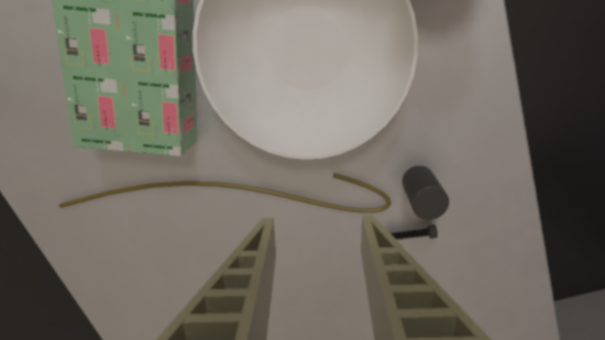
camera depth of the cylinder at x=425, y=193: 15 inches
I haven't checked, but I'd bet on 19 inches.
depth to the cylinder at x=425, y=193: 15 inches
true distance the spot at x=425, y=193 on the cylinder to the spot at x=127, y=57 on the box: 12 inches
